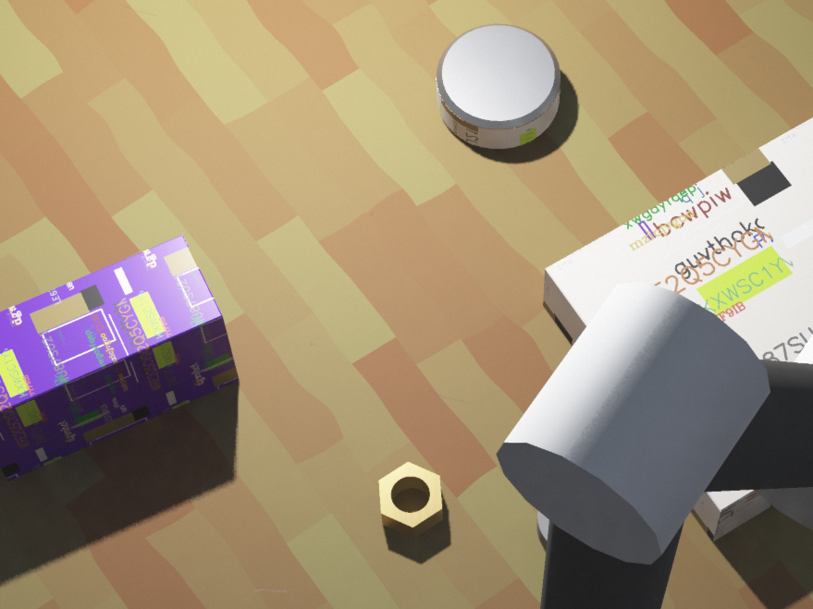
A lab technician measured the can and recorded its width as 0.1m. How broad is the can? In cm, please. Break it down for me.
Actual size = 10.0 cm (given)
So the width is 10.0 cm.
